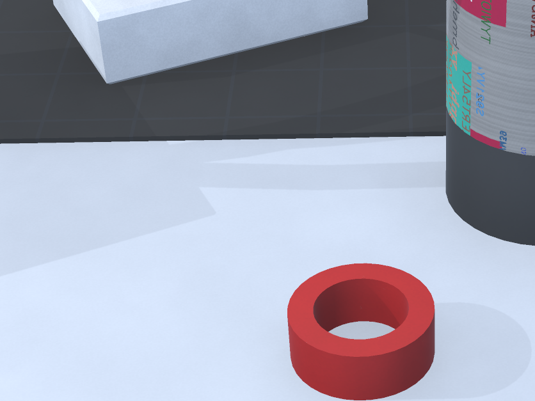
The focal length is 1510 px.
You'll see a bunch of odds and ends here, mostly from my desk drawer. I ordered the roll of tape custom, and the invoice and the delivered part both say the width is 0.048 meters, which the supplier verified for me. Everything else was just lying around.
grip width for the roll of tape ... 0.048 meters.
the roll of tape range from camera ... 0.487 meters.
